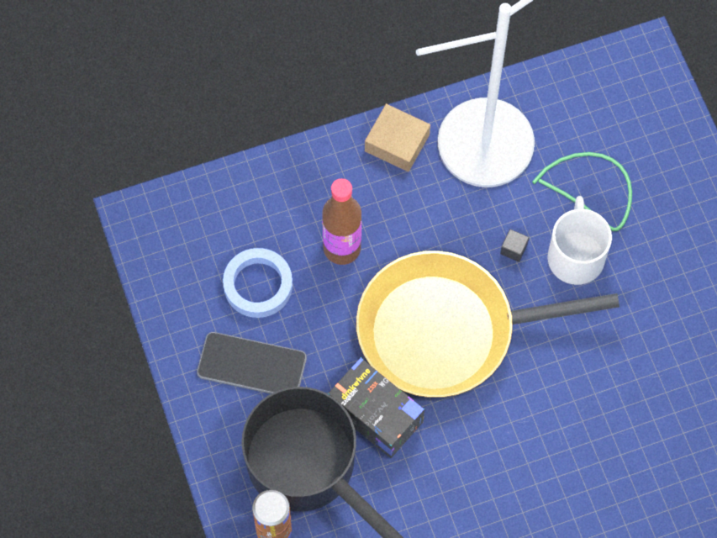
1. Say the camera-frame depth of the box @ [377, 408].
3.06 metres.
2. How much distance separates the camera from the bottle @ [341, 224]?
3.08 metres.
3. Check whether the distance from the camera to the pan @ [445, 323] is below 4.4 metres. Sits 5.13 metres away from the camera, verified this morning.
Nope.
